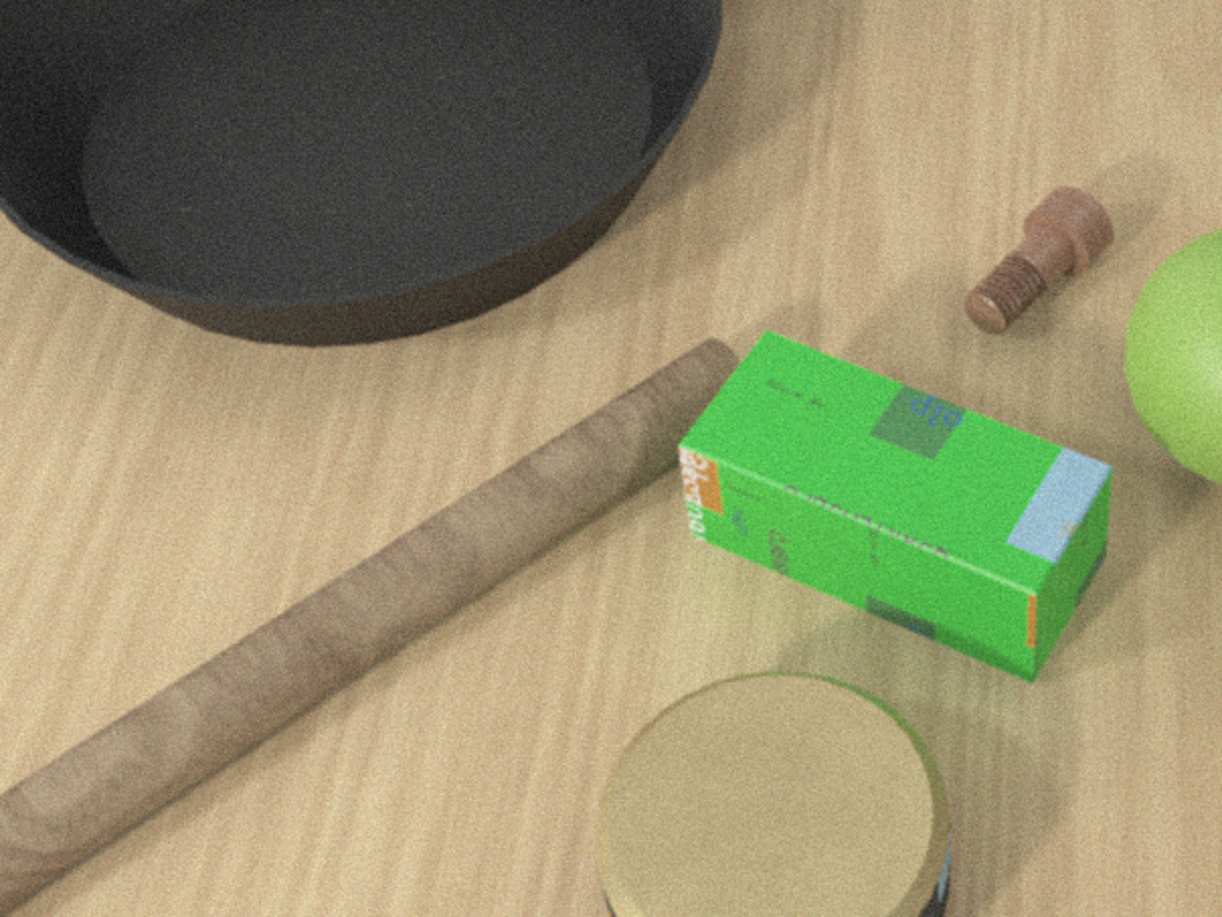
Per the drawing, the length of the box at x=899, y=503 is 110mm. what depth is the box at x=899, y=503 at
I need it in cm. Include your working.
Actual size = 11.0 cm, as given
Edges: (703, 414), (1089, 582)
Size in the image = sqrt((1089 - 703)^2 + (582 - 414)^2) = 421 px
Focal length ≈ 2300 px
Distance from the camera = focal length * actual size / size in the image = 2300 * 11.0 / 421 = 60.1 cm
